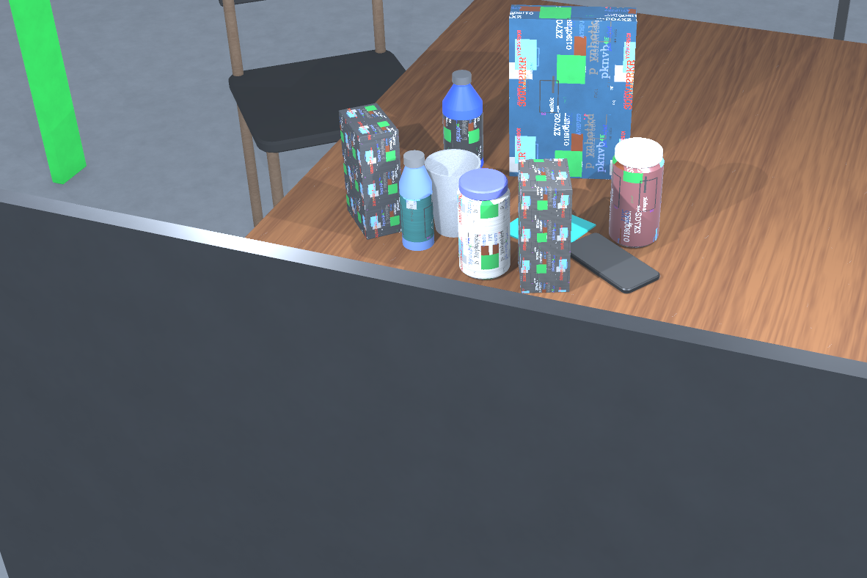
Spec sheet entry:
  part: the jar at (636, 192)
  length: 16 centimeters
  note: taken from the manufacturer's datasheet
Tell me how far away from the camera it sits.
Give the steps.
Actual size ≈ 16.0 cm, as given
Edge pixels: (631, 247), (640, 138)
Apparent size = sqrt((640 - 631)^2 + (247 - 138)^2) = 109 px
Focal length ≈ 1260 px
Depth = focal length * actual size / apparent size = 1260 * 16.0 / 109 = 185.0 cm
